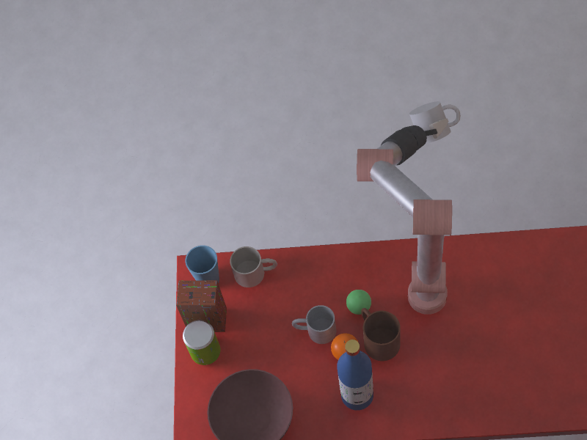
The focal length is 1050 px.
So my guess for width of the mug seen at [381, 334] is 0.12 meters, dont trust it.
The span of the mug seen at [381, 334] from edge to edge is 0.09 meters.
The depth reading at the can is 2.45 meters.
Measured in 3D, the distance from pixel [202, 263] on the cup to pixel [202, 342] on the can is 0.25 meters.
